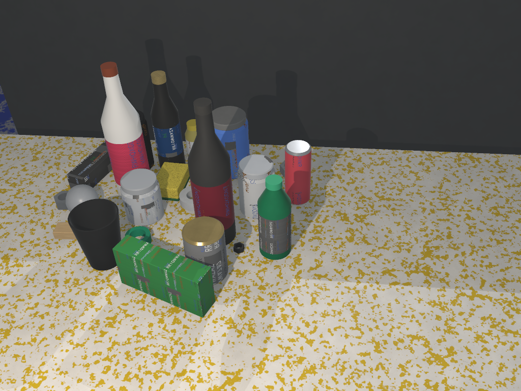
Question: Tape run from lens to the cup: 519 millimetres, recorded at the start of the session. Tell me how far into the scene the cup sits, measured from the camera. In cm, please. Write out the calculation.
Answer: Depth = 51.9 cm (from the question)
So the depth is 51.9 cm.
